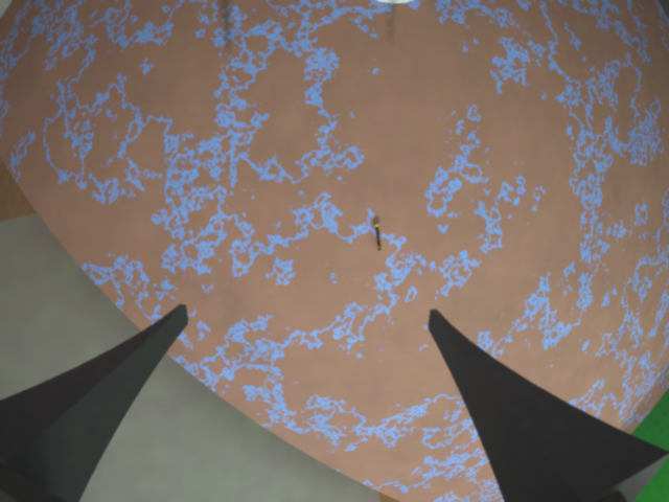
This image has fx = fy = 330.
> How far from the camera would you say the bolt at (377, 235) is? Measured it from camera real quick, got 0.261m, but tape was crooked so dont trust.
0.251m
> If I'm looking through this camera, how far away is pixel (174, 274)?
0.25m
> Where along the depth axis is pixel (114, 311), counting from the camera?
0.599m
